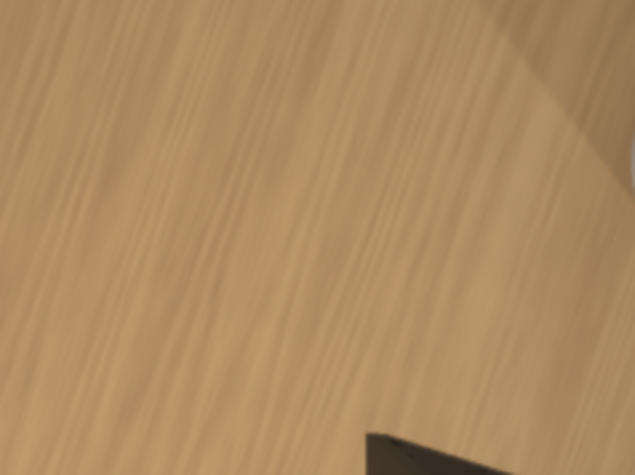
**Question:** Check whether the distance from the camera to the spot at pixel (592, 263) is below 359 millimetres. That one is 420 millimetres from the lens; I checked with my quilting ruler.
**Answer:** nope

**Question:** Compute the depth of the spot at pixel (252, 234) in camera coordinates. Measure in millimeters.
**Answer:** 389 millimetres

